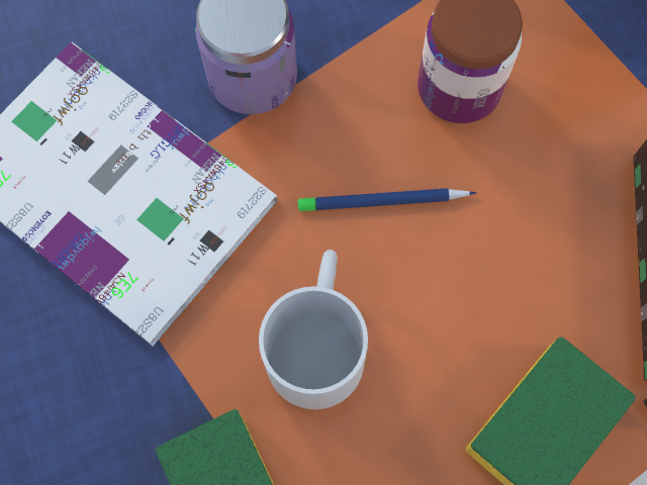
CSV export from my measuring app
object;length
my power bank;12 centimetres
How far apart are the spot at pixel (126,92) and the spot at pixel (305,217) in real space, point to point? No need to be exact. 18 centimetres.
